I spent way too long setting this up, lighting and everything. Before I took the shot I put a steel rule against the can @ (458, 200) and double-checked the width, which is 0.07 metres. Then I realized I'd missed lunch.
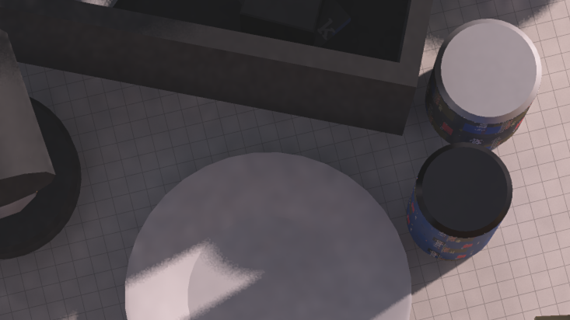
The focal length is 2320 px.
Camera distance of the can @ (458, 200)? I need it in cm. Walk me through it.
True span ≈ 7.0 cm (your figure)
Opposite edges: (416, 180), (500, 222)
Apparent span = √((500 − 416)² + (222 − 180)²) = 94 px
Depth = focal length × true span ÷ apparent span = 2320 × 7.0 ÷ 94 = 172.8 cm
